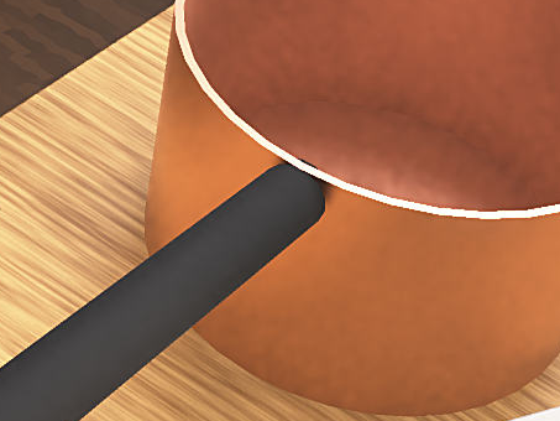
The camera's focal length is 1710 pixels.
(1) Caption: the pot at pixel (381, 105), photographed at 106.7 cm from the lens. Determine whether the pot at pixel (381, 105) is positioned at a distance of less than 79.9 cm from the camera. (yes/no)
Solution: No.
